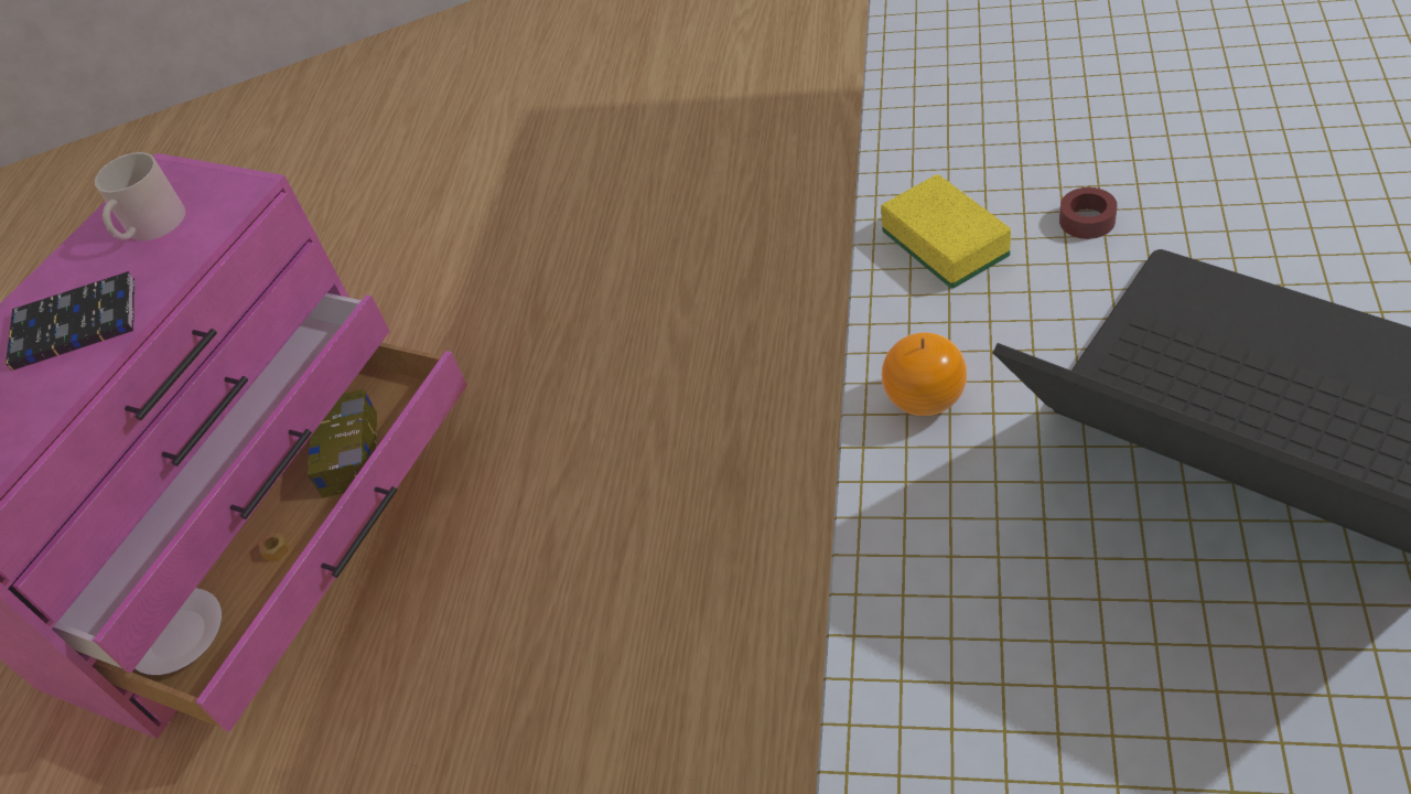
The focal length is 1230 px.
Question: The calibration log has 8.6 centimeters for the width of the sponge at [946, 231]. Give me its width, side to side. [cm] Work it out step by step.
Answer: Physical size ≈ 8.6 cm, as given
No estimate is needed, so the answer is 8.6 cm.
